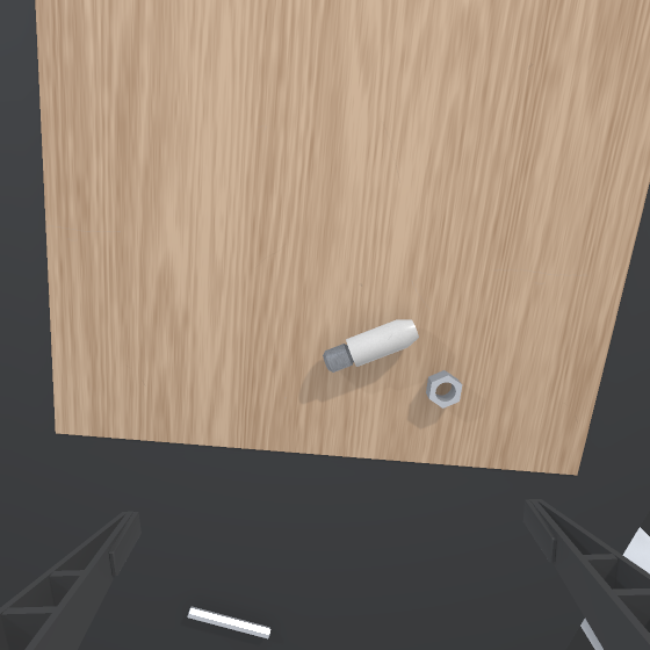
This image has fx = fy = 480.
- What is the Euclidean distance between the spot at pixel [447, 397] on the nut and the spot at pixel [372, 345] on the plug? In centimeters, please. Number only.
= 5.4
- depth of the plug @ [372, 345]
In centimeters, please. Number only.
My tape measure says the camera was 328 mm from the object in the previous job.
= 23.8
